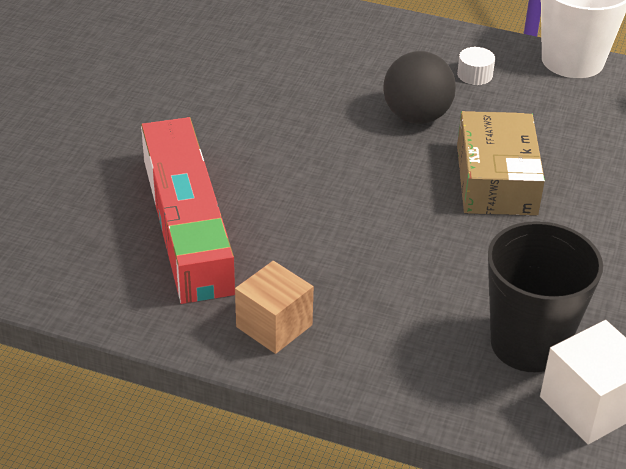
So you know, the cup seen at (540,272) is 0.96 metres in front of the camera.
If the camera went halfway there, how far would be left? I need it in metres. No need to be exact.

0.48 metres.

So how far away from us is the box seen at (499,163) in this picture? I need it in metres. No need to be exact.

Around 1.07 metres.

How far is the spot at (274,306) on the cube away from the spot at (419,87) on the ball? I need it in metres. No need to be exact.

Around 0.3 metres.

